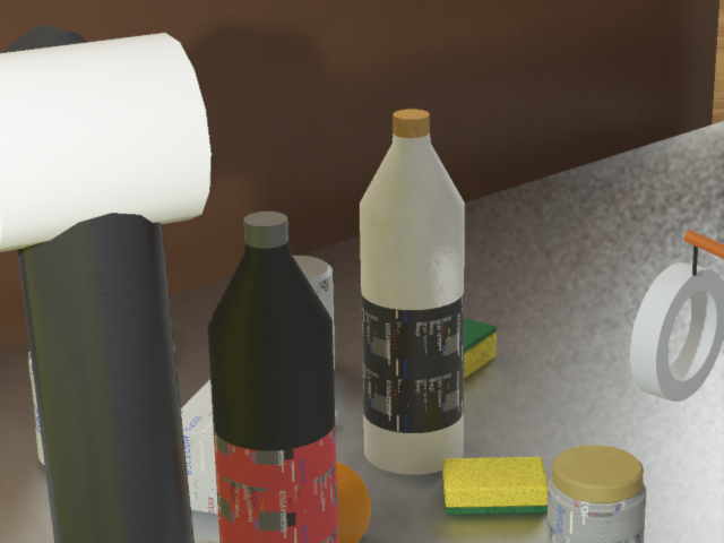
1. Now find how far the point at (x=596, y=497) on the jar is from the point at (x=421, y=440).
About 23.8 centimetres
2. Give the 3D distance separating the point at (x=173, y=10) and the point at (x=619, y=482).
About 82.5 centimetres
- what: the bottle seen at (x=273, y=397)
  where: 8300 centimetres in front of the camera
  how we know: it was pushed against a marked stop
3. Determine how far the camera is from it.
Roughly 115.3 centimetres. The 8300 centimetres figure must have the wrong number or unit.
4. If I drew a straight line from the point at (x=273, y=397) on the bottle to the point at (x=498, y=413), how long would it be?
About 44.9 centimetres
